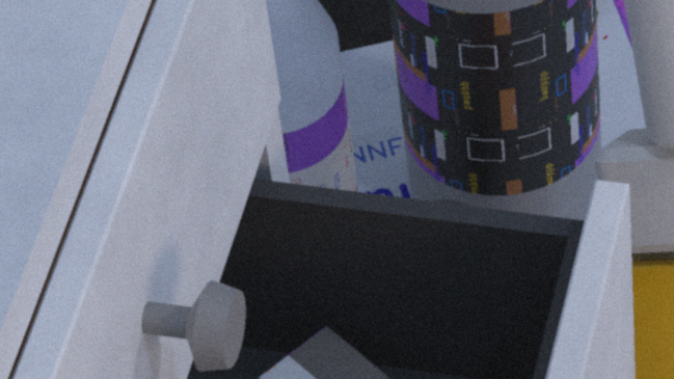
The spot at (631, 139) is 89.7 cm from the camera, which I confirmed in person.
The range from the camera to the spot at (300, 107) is 99.5 cm.
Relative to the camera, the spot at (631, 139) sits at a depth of 89.7 cm.
